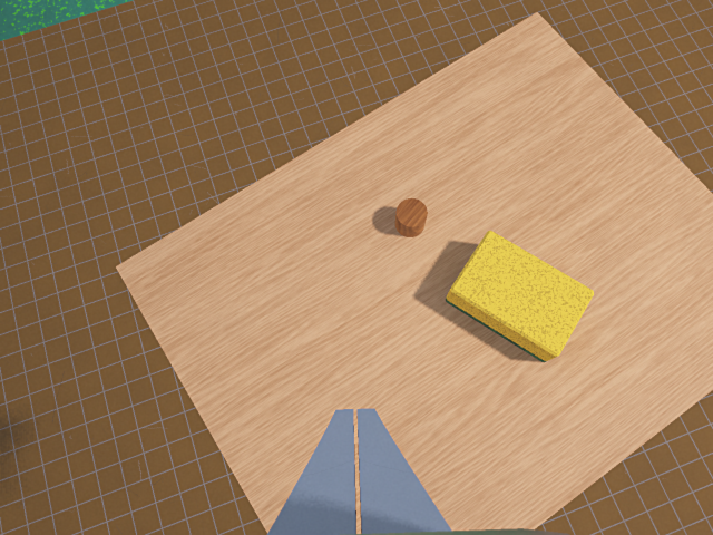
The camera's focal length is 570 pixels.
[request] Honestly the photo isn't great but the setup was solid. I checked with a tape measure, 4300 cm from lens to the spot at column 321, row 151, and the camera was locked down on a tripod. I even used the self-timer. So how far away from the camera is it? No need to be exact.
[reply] 4300 cm can't be right. It looks like about 51 cm.
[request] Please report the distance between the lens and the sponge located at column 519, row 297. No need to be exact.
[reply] I'd estimate 43 cm.
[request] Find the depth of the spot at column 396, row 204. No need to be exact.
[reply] It's 49 cm away.
